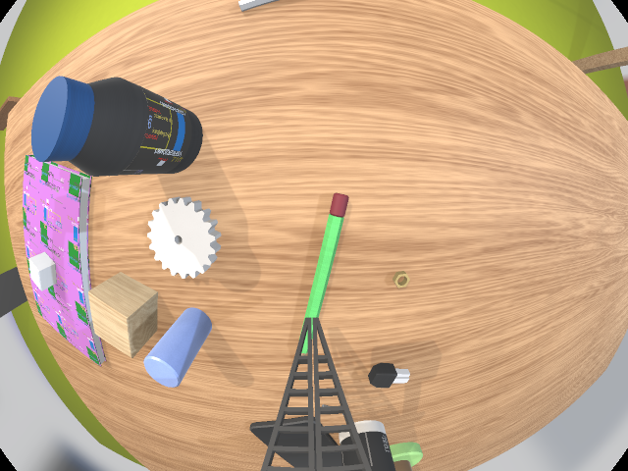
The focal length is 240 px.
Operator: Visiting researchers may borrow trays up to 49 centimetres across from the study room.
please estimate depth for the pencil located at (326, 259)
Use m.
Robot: 0.136m.
